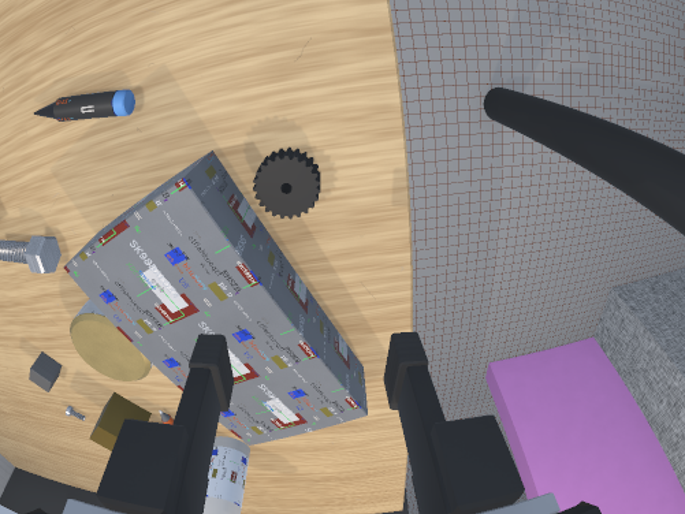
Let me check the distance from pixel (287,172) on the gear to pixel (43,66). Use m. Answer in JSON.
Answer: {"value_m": 0.204}
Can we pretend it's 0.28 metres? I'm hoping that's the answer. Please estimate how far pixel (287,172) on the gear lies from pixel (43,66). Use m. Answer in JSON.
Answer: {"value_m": 0.204}
